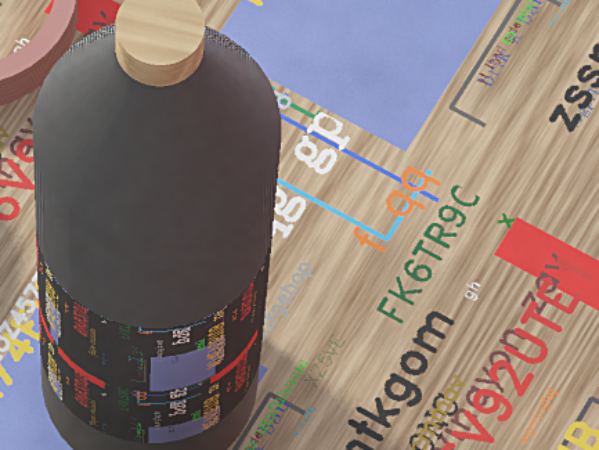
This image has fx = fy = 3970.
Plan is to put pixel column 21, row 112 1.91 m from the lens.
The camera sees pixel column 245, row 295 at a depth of 1.46 m.
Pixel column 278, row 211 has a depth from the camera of 1.64 m.
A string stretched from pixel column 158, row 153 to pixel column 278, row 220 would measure 0.29 m.
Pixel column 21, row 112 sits 1.66 m from the camera.
